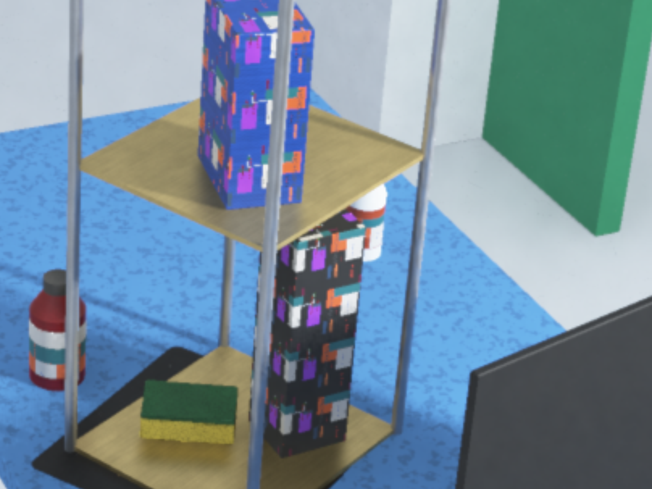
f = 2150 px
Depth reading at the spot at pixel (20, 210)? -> approx. 2.42 m
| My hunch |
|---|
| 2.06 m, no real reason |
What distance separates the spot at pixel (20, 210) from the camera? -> approx. 2.42 m
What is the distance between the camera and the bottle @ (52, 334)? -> approx. 2.09 m
